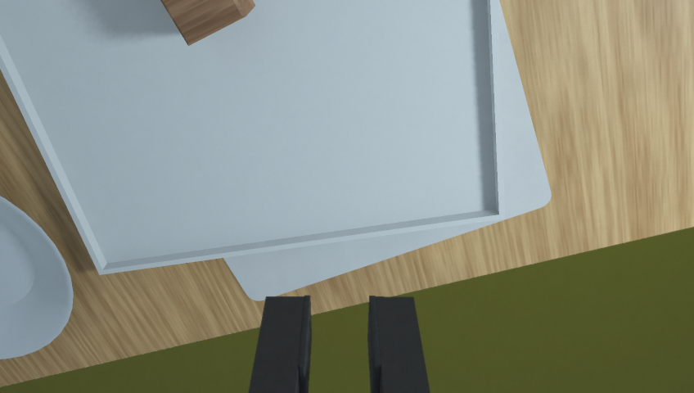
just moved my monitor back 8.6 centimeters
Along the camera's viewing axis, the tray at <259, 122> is 34.1 centimeters out.
